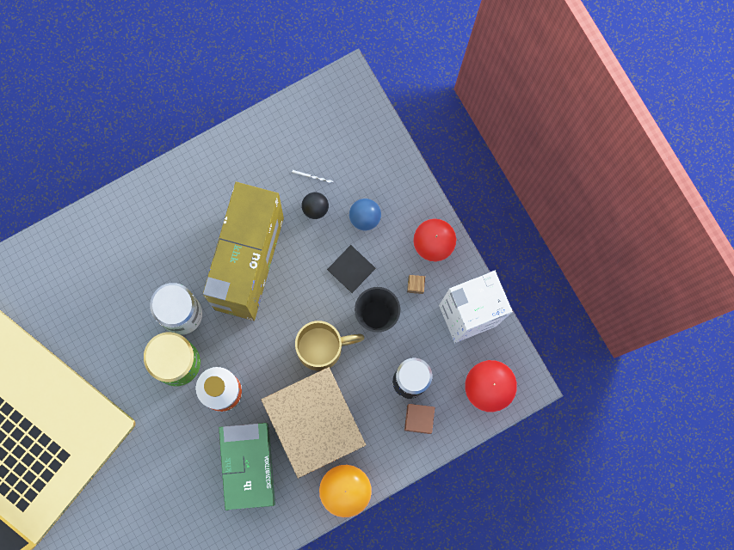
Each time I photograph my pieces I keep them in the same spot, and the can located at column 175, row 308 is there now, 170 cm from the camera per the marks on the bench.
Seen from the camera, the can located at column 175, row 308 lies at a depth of 170 cm.
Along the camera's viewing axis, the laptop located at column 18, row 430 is 177 cm out.
